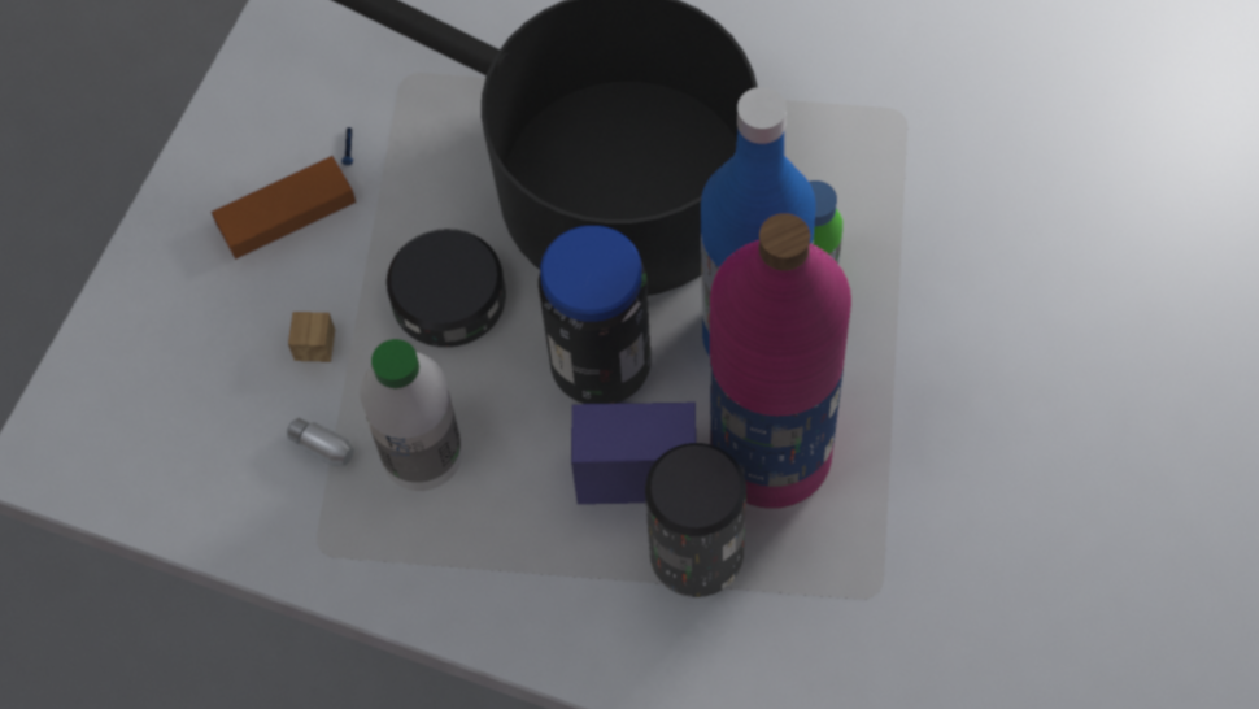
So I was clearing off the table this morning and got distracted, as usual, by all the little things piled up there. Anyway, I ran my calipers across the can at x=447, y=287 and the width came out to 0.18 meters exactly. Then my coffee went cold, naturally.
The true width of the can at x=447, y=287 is 0.18 meters.
